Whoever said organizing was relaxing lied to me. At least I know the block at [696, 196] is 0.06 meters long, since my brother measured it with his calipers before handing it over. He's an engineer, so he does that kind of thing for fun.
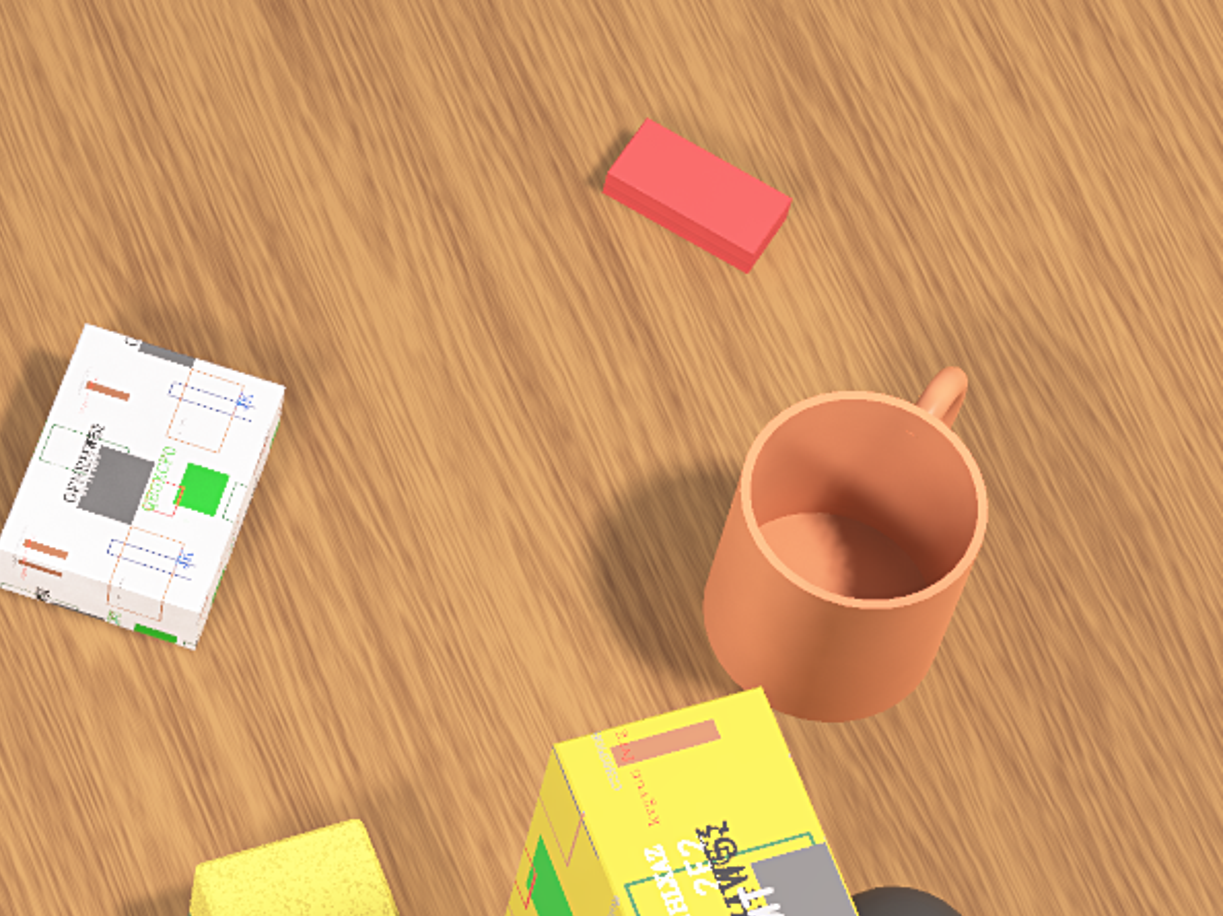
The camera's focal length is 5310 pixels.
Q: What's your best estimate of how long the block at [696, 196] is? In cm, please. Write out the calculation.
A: Physical size = 6.0 cm (from the question)
No estimate is needed, so the answer is 6.0 cm.
